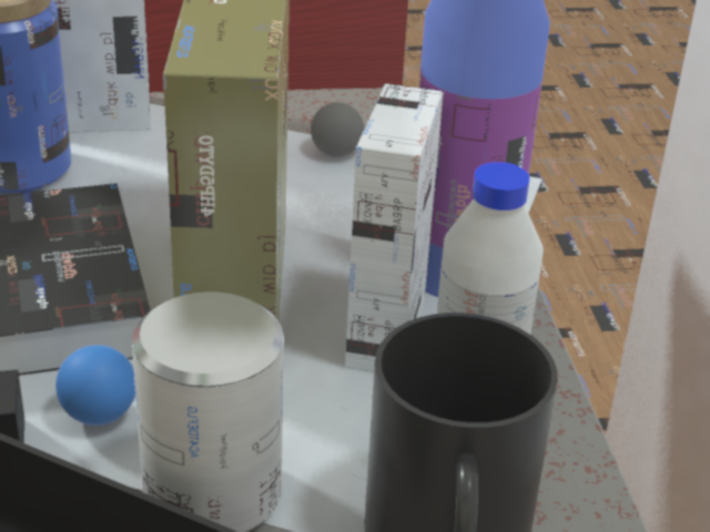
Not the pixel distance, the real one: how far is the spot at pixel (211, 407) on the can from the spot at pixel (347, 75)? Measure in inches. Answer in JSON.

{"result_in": 33.3}

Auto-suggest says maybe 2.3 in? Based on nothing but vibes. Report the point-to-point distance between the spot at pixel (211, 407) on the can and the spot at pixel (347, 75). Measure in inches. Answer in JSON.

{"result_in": 33.3}

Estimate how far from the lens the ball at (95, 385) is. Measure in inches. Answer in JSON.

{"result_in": 26.8}

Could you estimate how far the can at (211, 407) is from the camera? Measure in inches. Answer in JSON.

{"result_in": 23}

